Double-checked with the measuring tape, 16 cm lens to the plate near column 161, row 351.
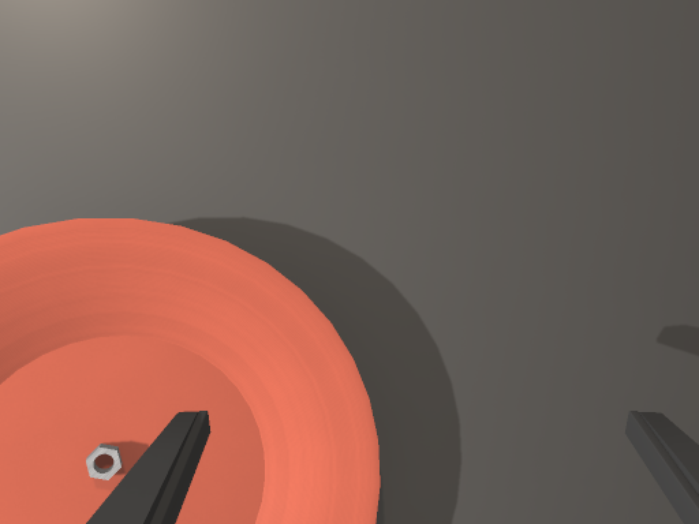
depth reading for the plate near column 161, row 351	16 cm
